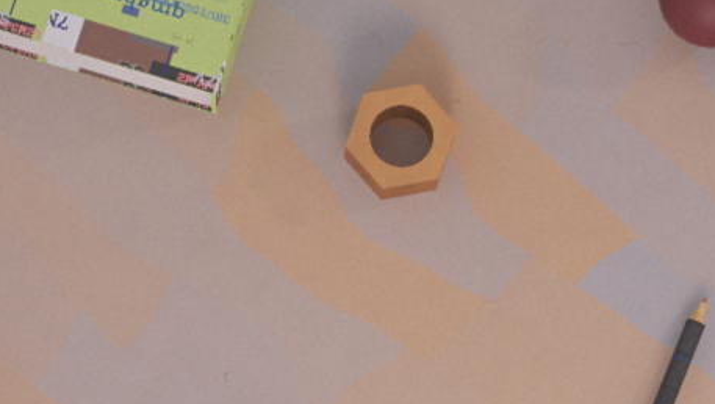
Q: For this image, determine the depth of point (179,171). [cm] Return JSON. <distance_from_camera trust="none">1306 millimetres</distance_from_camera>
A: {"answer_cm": 118.2}
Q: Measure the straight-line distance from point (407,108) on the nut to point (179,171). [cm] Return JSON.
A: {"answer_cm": 9.3}
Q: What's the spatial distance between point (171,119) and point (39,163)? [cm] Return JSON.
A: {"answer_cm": 5.5}
